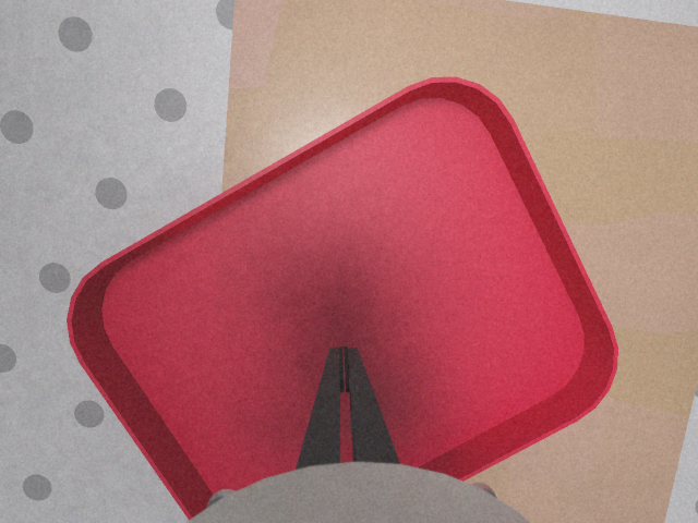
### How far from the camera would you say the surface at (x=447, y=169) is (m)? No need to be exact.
0.18 m

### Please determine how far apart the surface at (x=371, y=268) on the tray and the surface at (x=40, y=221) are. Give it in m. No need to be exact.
0.17 m

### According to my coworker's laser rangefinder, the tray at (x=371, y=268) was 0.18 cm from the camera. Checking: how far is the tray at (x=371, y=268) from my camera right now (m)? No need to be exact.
It looks closer to 0.18 m, so I'd double-check that 0.18 cm.

